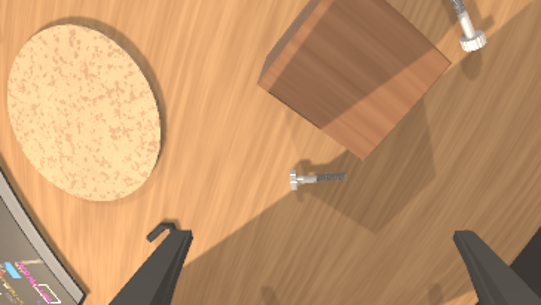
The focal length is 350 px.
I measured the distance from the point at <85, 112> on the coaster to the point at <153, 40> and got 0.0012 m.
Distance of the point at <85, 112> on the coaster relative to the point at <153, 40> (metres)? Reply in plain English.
Roughly 0.052 m. The 0.0012 m figure must have the wrong number or unit.

